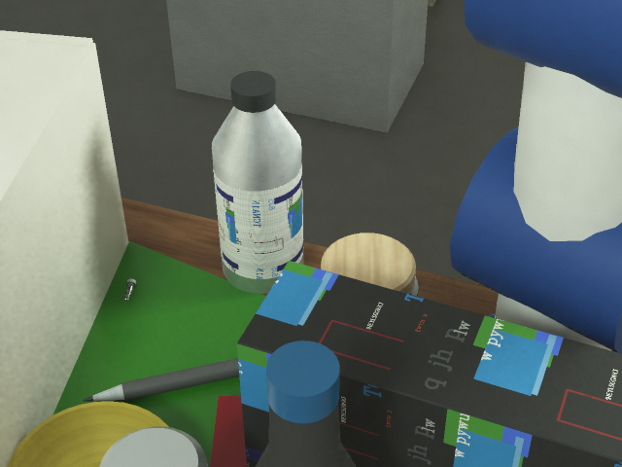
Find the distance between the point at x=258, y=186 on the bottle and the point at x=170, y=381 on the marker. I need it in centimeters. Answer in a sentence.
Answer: It comes to 14.4 cm.
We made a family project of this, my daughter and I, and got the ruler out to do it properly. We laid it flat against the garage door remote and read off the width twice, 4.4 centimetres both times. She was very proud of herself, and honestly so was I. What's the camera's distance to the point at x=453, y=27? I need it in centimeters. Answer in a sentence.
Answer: I'd estimate 287.3 cm.
